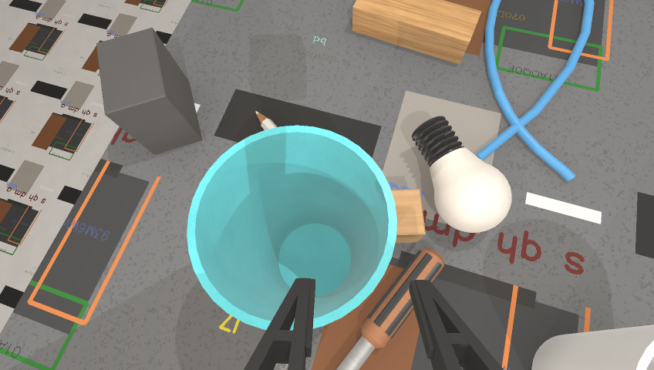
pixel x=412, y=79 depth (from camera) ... 11 inches
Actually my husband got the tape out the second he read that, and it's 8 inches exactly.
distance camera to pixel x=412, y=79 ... 8 inches
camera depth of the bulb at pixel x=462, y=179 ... 6 inches
